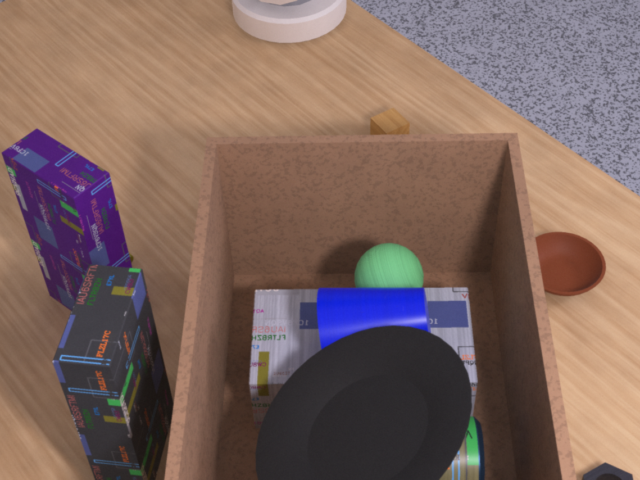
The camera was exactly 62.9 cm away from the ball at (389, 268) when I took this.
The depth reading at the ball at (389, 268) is 62.9 cm.
